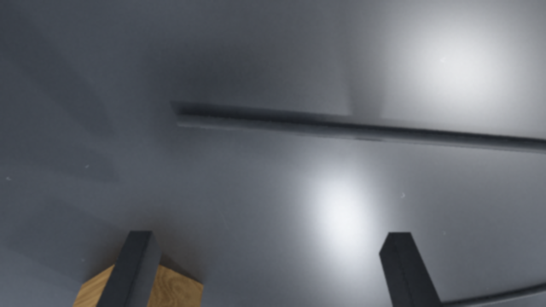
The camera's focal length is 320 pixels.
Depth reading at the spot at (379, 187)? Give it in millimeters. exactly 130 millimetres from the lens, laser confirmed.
130
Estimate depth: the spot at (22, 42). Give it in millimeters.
88
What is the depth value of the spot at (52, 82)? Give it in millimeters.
96
